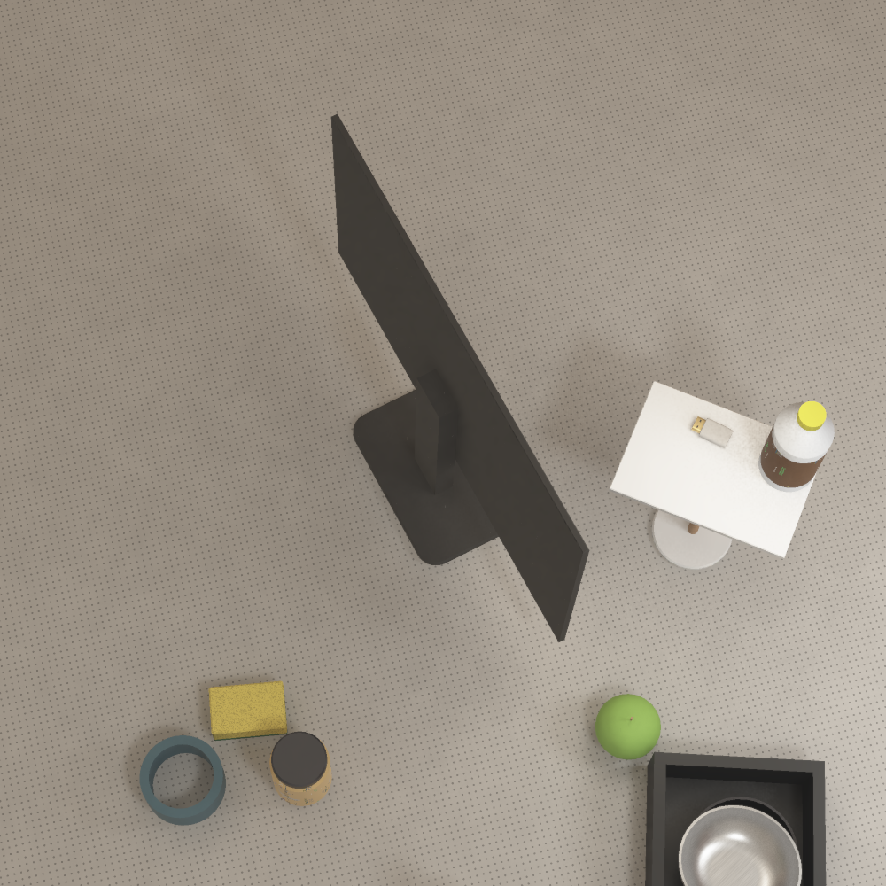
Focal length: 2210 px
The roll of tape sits 2.62 metres from the camera.
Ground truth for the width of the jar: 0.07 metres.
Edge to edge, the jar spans 0.07 metres.
